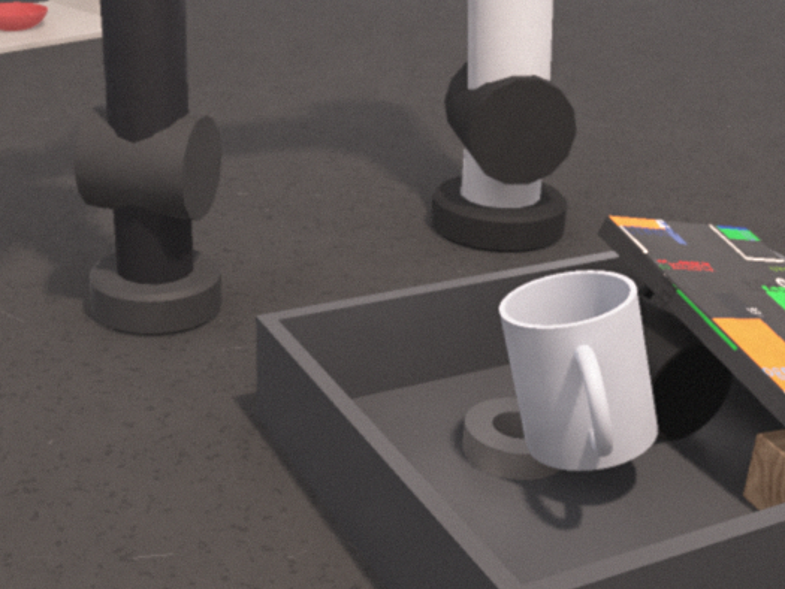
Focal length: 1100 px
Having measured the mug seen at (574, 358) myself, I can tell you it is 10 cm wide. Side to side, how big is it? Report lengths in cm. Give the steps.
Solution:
Real size = 10.0 cm (as stated)
So the width is 10.0 cm.
